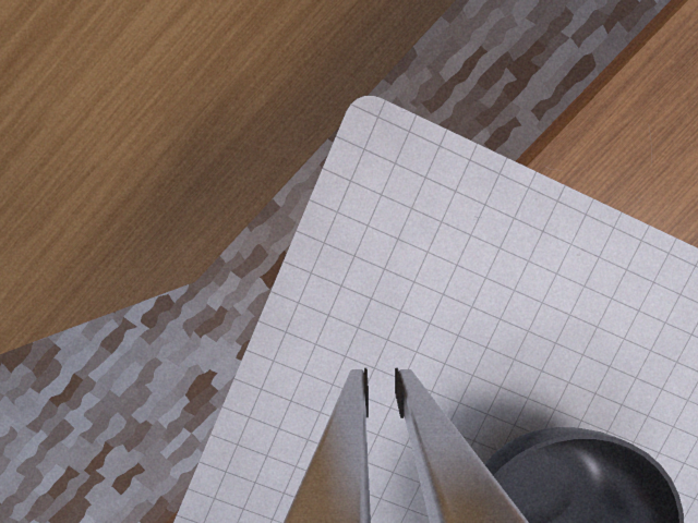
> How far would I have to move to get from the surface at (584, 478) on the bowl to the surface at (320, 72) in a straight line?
Measured in 3D, the distance from the surface at (584, 478) on the bowl to the surface at (320, 72) is 25.5 inches.
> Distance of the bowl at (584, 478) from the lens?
The depth of the bowl at (584, 478) is 9.5 inches.
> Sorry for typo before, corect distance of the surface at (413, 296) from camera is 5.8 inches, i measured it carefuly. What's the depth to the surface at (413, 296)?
Seen from the camera, the surface at (413, 296) lies at a depth of 5.8 inches.
